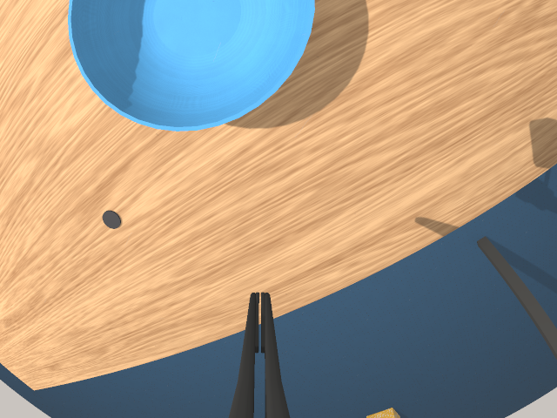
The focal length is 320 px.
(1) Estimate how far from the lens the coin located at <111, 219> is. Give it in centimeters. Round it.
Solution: Estimated at 30 centimetres.
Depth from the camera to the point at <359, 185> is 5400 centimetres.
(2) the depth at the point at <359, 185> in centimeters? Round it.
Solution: That 5400 centimetres doesn't fit this picture. I'd estimate 28 centimetres.
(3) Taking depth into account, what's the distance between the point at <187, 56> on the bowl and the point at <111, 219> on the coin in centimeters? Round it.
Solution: Approximately 18 centimetres.
